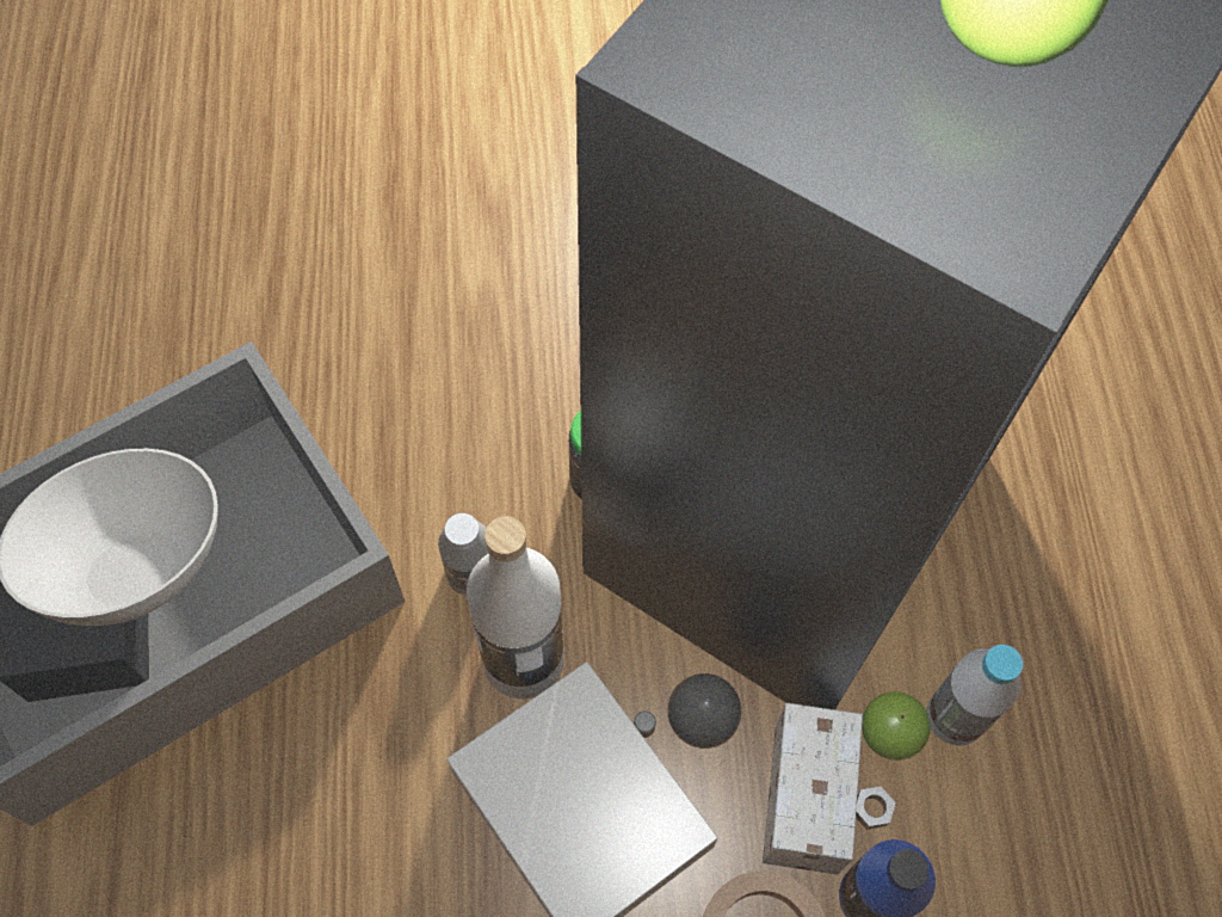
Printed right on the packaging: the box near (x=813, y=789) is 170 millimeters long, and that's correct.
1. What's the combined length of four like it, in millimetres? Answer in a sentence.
It works out to 680 millimeters.
